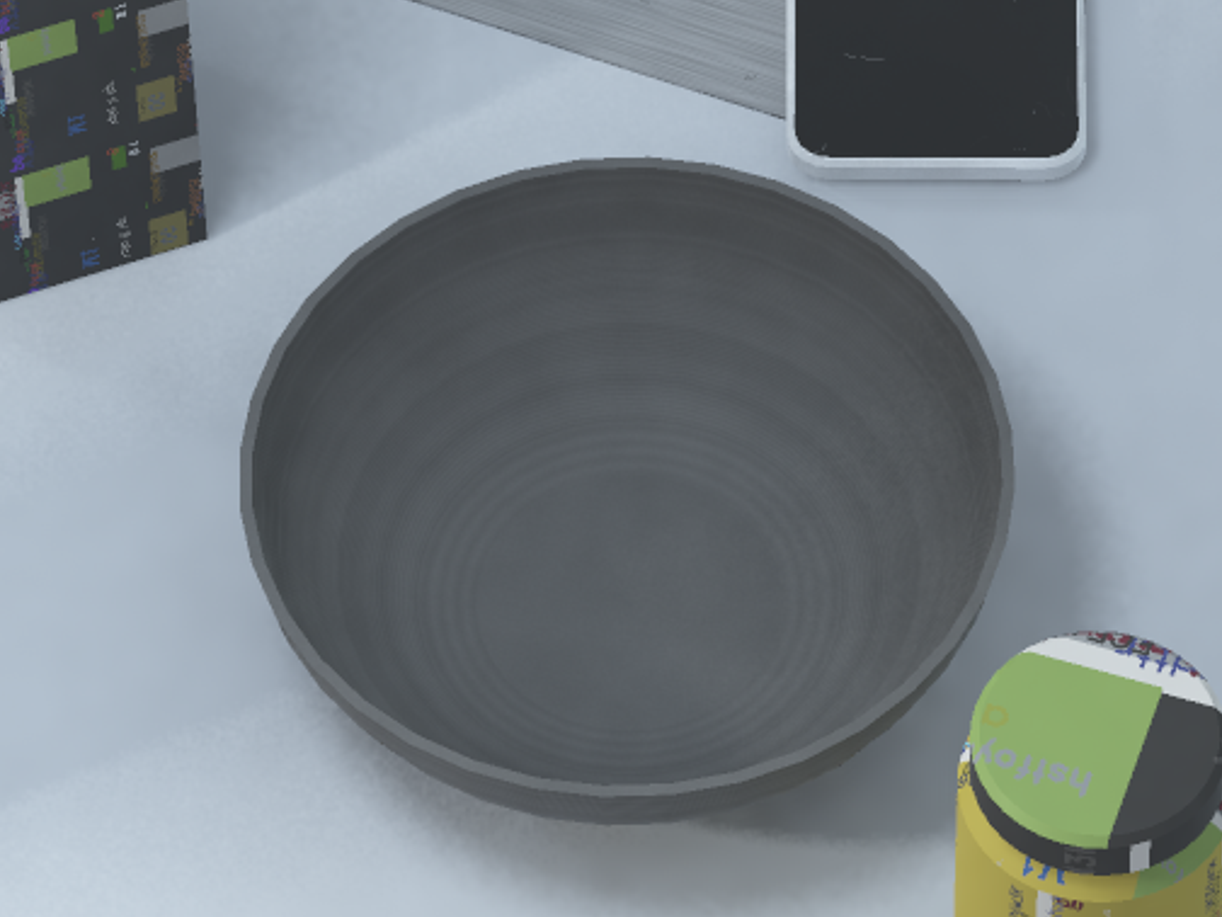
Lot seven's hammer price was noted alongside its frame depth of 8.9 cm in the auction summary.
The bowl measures 18 cm across.
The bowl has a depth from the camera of 225 cm.
